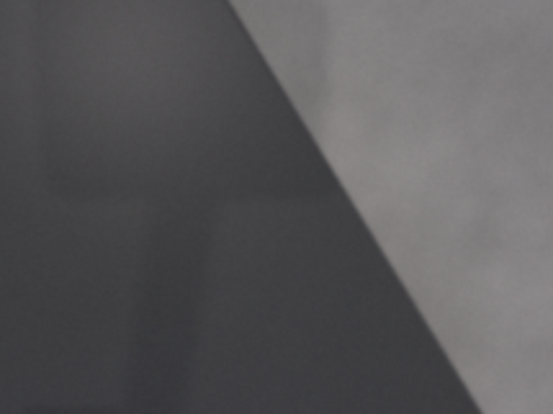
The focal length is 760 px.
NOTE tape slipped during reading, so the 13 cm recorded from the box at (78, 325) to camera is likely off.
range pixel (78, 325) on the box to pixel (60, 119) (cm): 5
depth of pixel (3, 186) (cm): 16
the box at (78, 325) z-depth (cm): 18
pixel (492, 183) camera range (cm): 24
